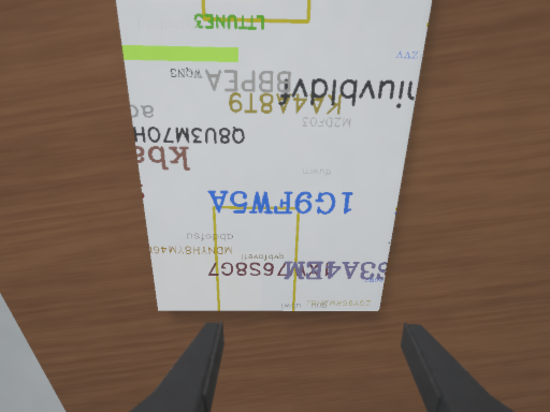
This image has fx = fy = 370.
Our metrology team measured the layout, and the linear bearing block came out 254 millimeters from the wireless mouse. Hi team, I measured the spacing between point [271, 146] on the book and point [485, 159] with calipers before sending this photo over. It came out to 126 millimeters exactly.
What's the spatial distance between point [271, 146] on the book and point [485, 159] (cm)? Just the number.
12.6
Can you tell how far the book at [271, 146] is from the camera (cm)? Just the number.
19.8
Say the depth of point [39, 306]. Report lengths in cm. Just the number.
25.1
